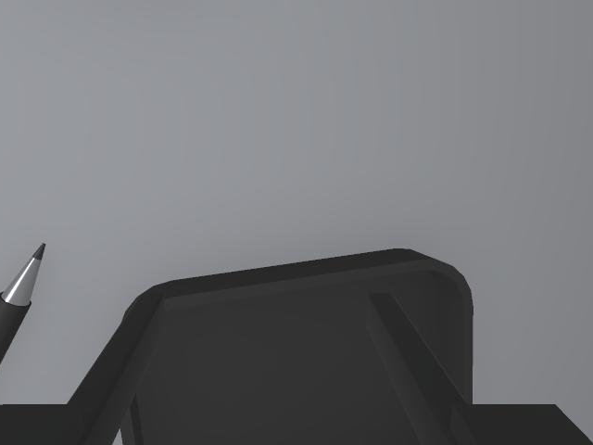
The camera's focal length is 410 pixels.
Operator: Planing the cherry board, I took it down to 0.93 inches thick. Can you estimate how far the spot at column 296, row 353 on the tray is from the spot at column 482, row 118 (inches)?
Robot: 6 inches.
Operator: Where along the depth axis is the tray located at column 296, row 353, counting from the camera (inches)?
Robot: 7 inches.
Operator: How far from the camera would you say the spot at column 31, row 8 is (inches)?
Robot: 6 inches.
